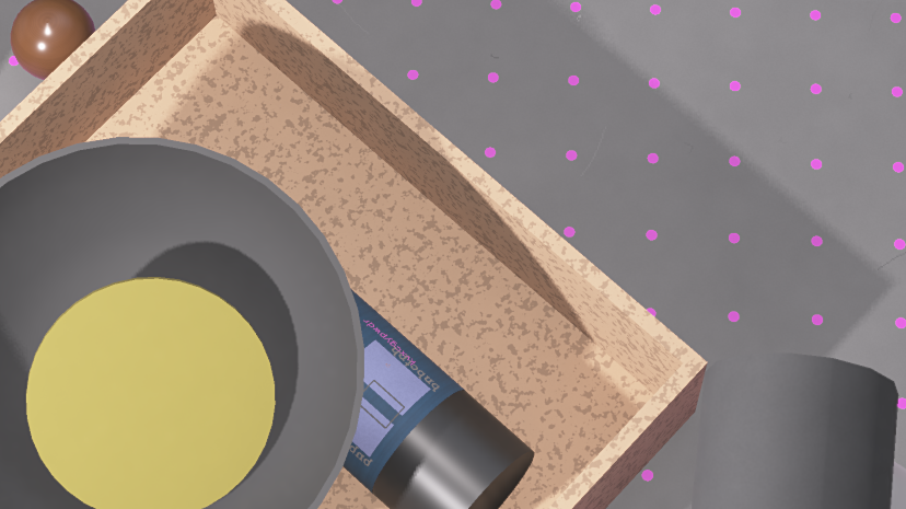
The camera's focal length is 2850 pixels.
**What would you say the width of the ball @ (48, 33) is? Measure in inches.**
About 1.5 inches.

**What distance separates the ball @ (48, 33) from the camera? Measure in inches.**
About 51.5 inches.

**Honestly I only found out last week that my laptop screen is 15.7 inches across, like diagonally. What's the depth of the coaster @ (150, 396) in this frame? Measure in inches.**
About 47.2 inches.

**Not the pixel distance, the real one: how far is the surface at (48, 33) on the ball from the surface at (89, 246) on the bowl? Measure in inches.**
About 4.9 inches.

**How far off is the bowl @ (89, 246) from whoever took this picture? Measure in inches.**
About 48.4 inches.

